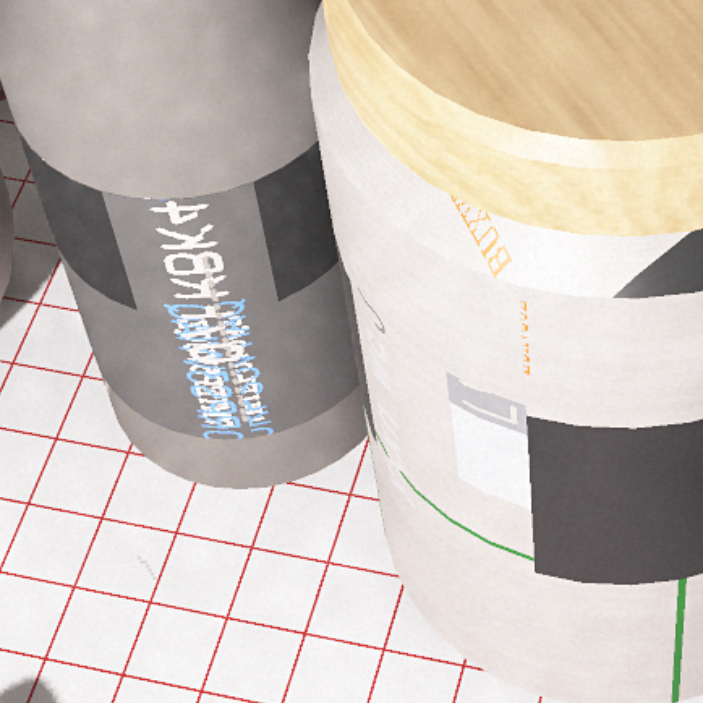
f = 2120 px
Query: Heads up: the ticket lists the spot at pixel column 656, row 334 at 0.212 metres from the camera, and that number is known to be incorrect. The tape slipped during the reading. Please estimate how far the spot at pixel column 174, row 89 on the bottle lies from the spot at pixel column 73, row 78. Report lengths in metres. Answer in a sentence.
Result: Taking depth into account, the spot at pixel column 174, row 89 on the bottle and the spot at pixel column 73, row 78 are 0.013 metres apart.
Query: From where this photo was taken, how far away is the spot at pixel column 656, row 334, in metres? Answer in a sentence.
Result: Along the camera's viewing axis, the spot at pixel column 656, row 334 is 0.228 metres out.
